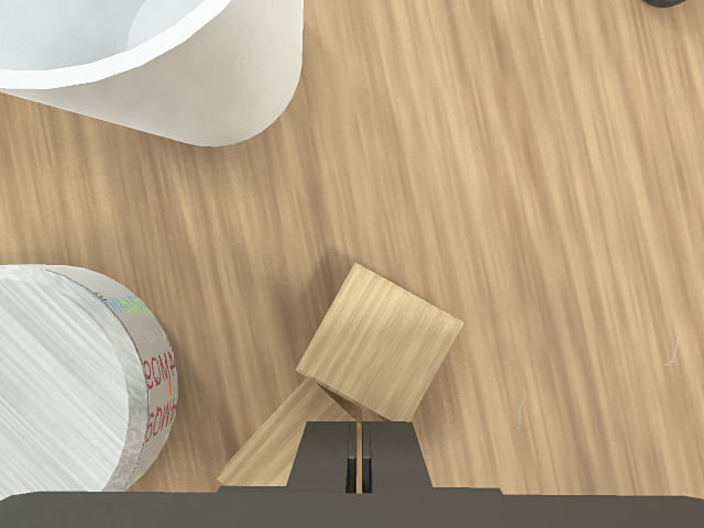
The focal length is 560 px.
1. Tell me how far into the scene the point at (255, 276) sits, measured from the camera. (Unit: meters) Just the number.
0.198
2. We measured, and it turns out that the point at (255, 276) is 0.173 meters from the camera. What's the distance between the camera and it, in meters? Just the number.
0.173
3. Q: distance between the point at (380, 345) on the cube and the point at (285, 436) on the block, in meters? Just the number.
0.04
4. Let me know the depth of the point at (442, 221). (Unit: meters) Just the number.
0.171
